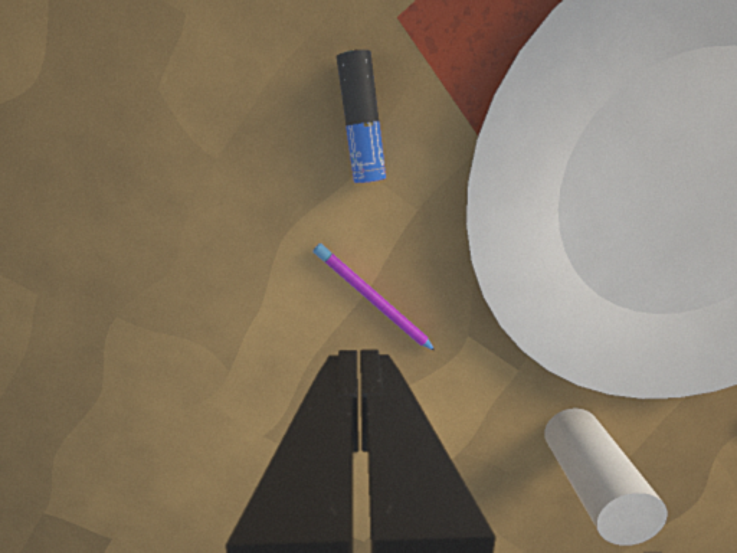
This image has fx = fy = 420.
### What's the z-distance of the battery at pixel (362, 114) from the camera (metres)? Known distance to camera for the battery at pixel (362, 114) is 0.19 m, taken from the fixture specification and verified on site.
0.19 m

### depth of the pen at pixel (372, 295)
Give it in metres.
approx. 0.229 m

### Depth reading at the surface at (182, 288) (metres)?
approx. 0.234 m

